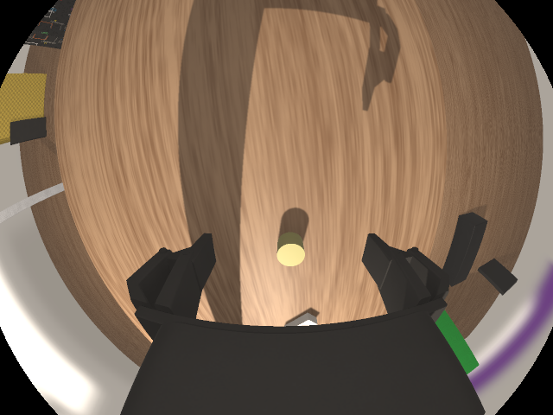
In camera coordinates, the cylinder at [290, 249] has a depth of 19.2 cm.
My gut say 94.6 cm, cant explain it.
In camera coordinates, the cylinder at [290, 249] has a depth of 19.2 cm.
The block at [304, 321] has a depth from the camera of 25.4 cm.
